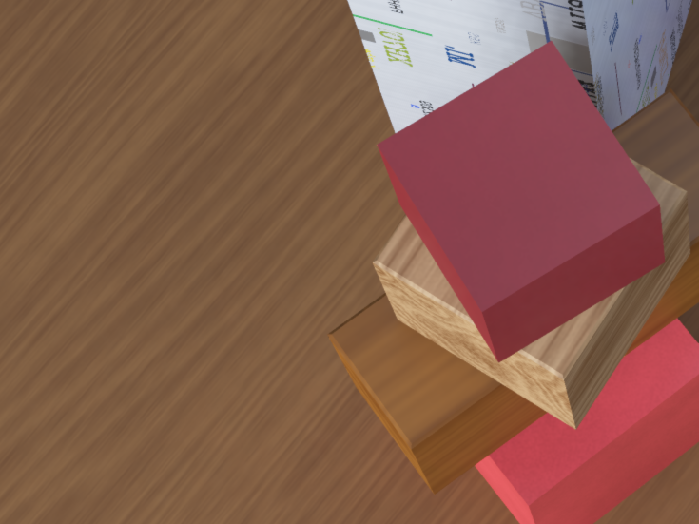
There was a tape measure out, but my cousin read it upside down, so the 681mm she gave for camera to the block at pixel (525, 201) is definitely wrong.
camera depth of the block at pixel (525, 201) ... 533mm
